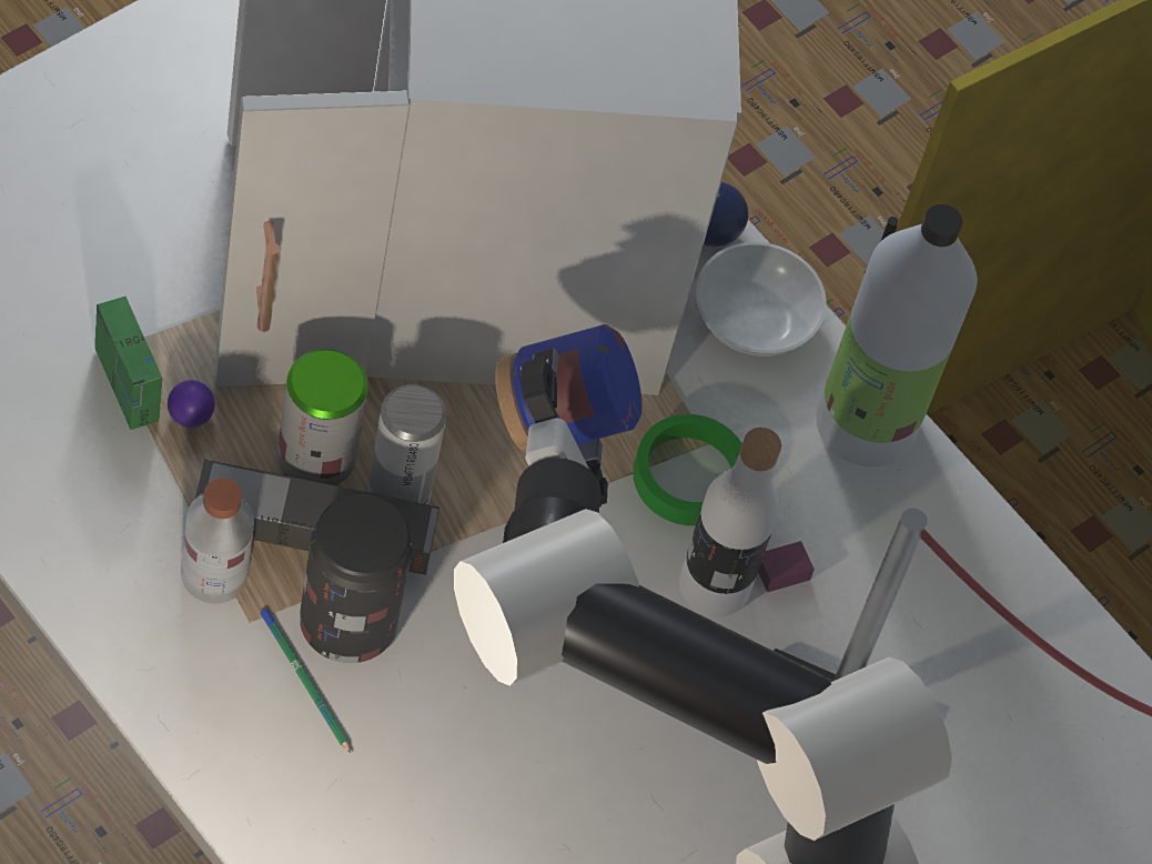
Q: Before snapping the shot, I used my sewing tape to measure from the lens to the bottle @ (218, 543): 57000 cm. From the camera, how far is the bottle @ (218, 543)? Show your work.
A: 57000 cm can't be right, so I'll go by the picture.
Physical size ~ 5.4 cm
Edge pixels: (184, 536), (251, 544)
Size in the image = sqrt((251 - 184)**2 + (544 - 536)**2) = 67 px
Focal length ~ 3890 px
Depth = focal length * physical size / size in the image = 3890 * 5.4 / 67 = 313.5 cm
